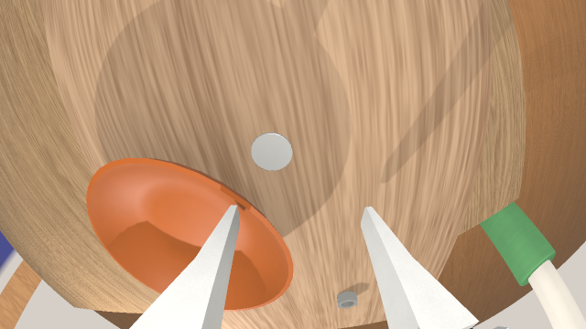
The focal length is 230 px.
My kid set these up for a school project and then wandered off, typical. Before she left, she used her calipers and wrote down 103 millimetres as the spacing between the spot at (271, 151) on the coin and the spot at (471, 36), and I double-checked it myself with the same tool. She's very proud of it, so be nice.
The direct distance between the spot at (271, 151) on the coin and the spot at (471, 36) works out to 103 millimetres.
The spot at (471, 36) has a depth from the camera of 68 millimetres.
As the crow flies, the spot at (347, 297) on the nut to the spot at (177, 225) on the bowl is 128 millimetres.
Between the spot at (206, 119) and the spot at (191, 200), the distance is 44 millimetres.
